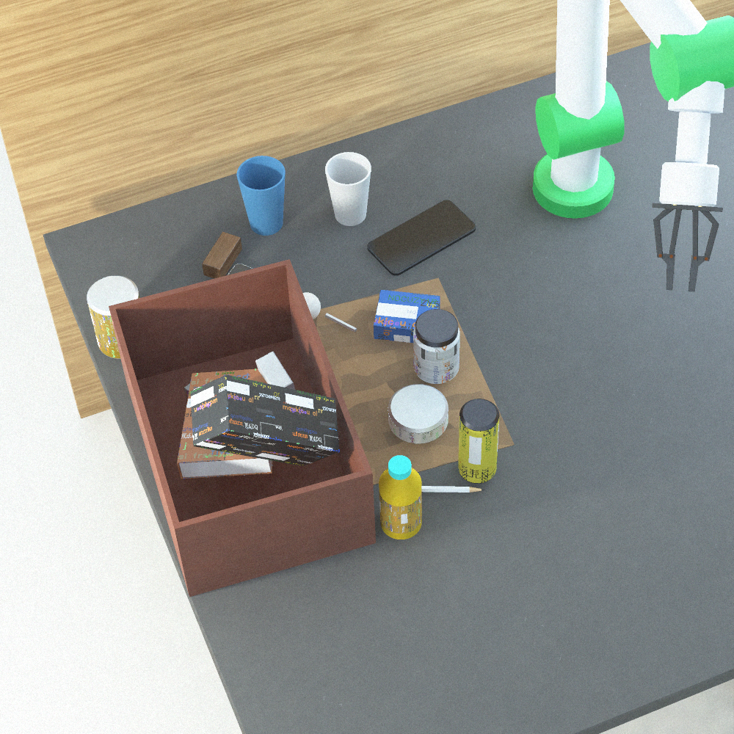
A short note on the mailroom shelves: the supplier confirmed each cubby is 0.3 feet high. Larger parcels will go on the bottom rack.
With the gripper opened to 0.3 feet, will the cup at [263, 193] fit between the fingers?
yes
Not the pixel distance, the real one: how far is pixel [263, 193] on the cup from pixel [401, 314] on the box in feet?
approx. 0.9 feet
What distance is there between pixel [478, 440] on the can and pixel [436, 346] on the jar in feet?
approx. 0.6 feet
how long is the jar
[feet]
approx. 0.4 feet
